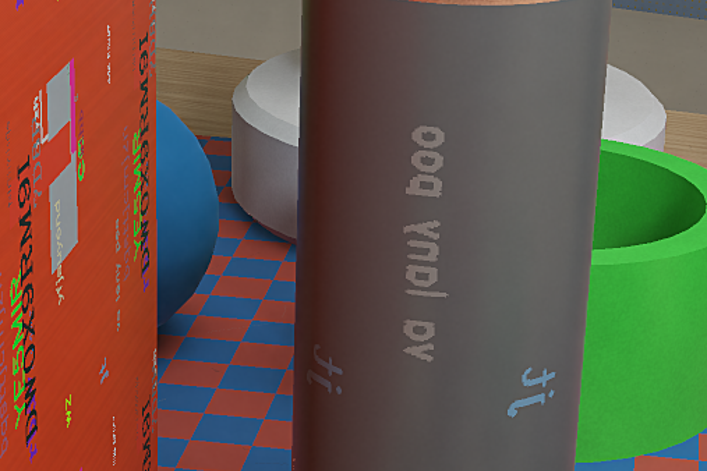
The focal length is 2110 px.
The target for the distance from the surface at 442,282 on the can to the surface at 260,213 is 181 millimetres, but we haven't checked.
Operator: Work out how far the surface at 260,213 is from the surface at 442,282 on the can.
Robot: about 251 millimetres
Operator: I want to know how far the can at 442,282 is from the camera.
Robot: about 354 millimetres
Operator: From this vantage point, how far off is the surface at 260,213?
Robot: about 601 millimetres
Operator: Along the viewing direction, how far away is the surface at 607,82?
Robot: about 634 millimetres
